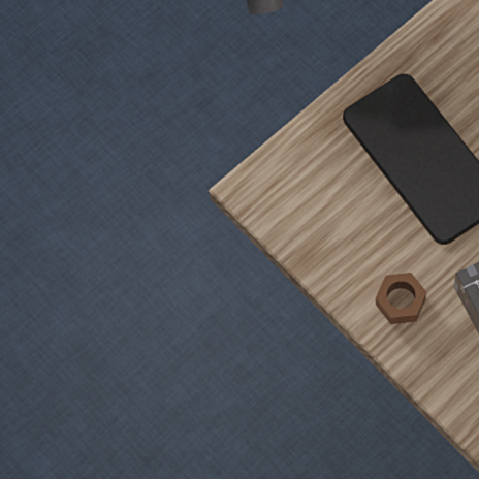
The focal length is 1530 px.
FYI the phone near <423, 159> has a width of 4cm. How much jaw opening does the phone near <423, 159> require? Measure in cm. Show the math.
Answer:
Physical size = 4.0 cm, as given
Answer: 4.0 cm
